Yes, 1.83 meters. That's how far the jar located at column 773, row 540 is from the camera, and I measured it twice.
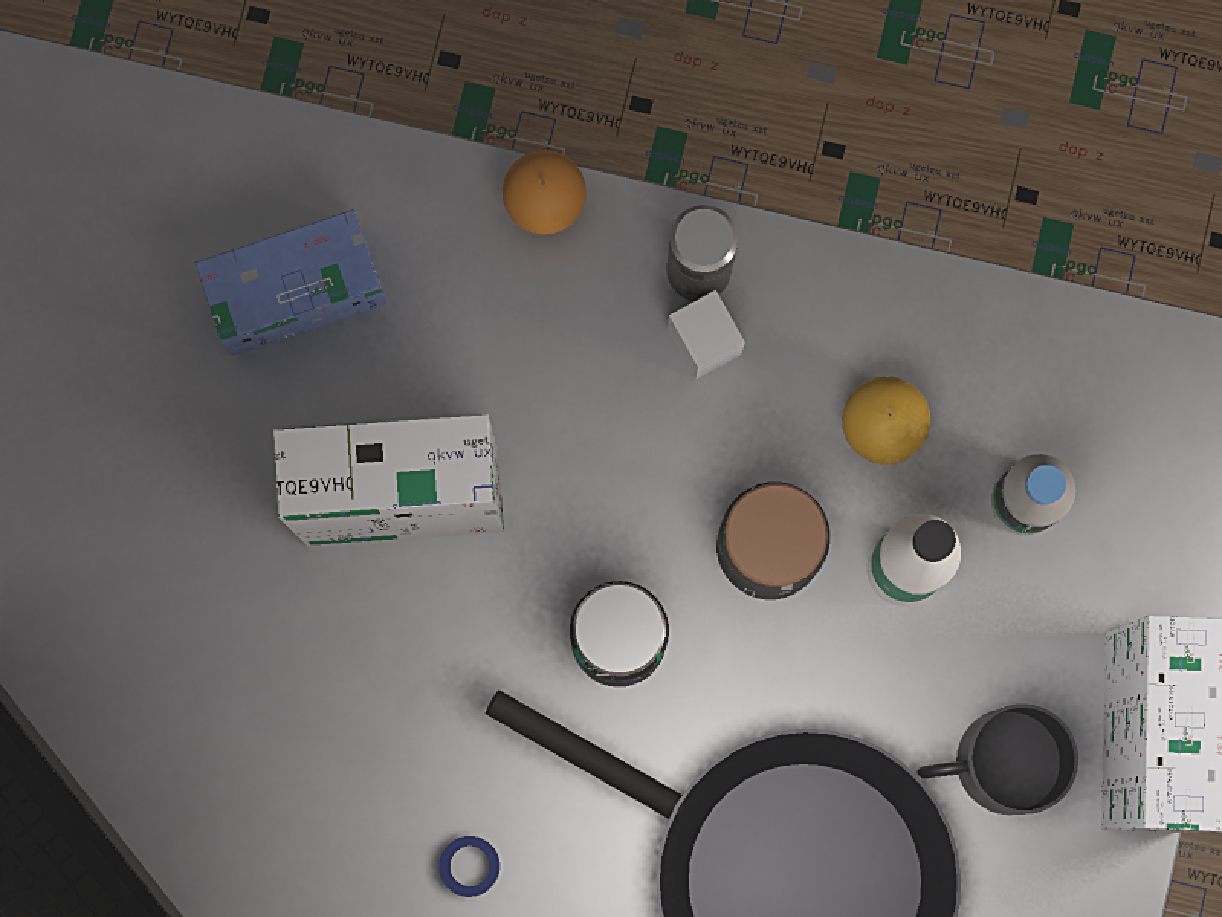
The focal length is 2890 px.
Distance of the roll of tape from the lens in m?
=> 1.87
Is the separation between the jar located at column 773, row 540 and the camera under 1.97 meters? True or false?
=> True
